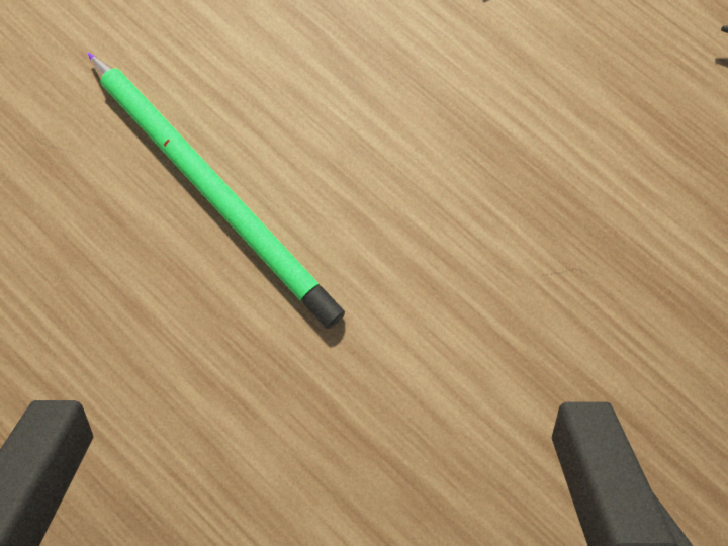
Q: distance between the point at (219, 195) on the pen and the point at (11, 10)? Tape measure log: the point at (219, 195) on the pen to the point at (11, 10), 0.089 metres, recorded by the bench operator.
0.089 metres
